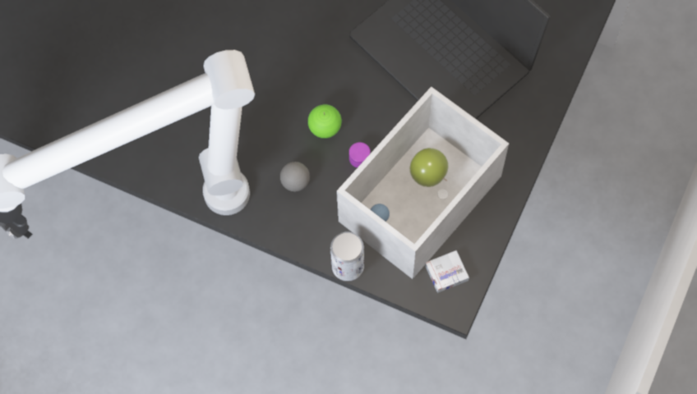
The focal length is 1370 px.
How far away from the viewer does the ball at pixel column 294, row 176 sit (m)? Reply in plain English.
The distance from the camera to the ball at pixel column 294, row 176 is 2.85 m.
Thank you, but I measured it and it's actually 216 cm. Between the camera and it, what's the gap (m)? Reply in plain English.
The distance between the lens and the ball at pixel column 294, row 176 is 2.16 m.
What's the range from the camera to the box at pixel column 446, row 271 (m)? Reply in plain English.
The camera sees the box at pixel column 446, row 271 at a depth of 2.13 m.
